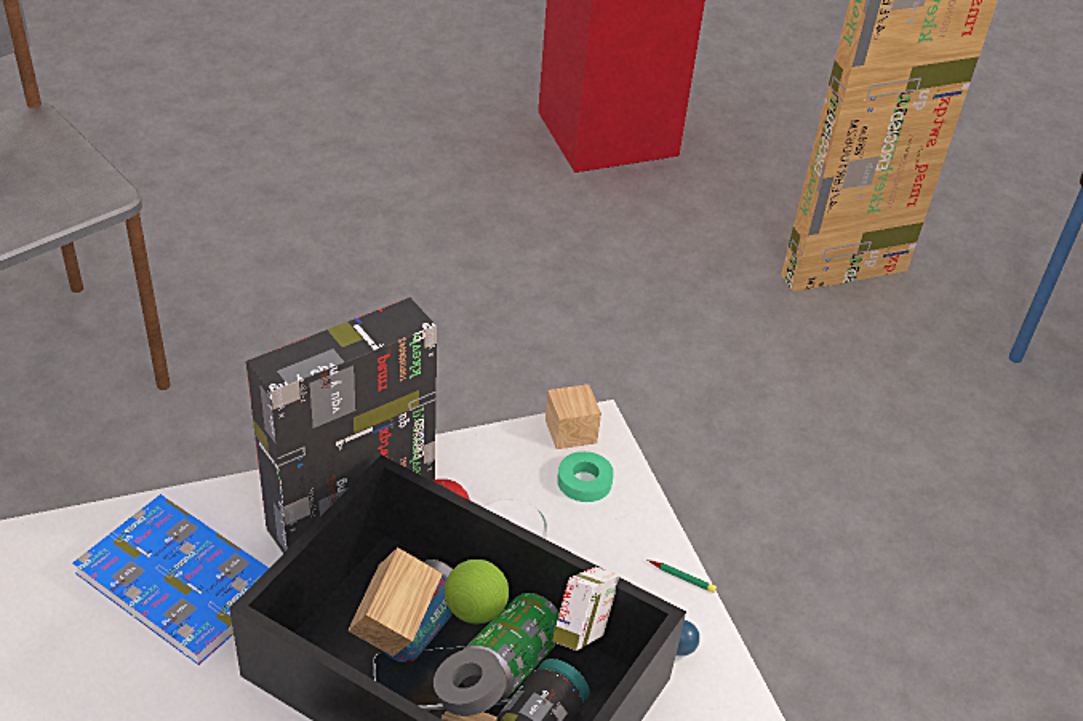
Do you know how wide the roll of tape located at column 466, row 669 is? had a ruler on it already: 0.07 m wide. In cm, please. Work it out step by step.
Actual size ≈ 7.0 cm (your figure)
No estimate is needed, so the answer is 7.0 cm.
